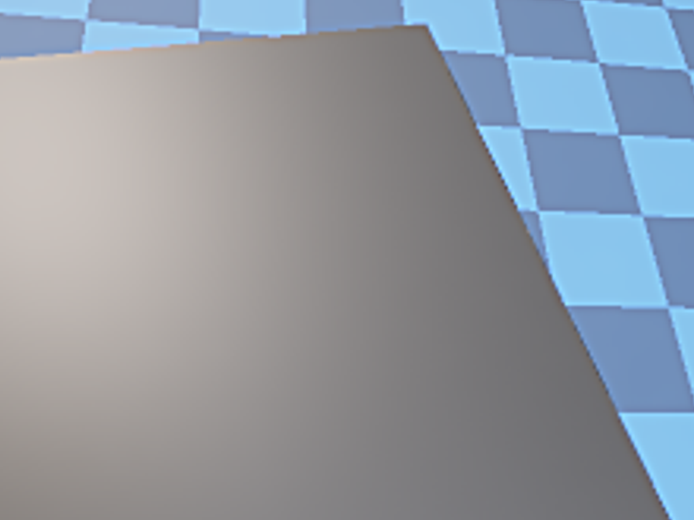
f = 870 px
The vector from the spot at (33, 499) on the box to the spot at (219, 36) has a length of 187 mm.
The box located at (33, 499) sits 148 mm from the camera.
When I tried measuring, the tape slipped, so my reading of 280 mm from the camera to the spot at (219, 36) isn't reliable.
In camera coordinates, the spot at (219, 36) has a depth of 296 mm.
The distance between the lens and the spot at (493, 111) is 292 mm.
